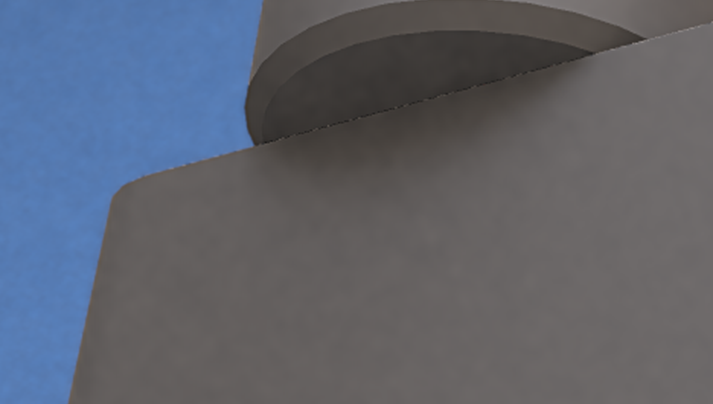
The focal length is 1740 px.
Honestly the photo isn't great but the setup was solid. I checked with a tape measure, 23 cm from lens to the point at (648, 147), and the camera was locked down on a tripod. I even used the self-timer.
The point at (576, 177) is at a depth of 23 cm.
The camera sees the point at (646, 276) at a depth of 22 cm.
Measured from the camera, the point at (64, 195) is 238 cm away.
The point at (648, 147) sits 23 cm from the camera.
